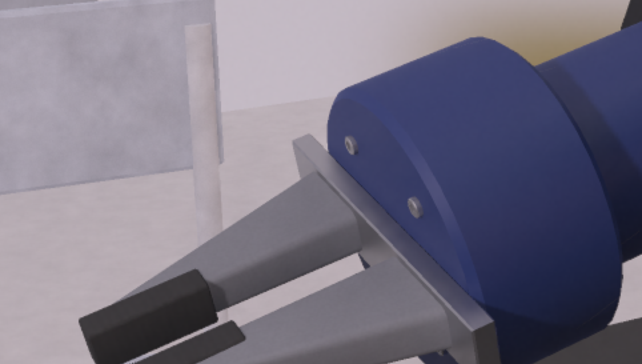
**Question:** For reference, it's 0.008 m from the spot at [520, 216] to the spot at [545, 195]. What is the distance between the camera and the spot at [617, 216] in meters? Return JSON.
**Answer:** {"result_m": 0.343}

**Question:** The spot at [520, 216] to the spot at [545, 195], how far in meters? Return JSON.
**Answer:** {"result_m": 0.008}

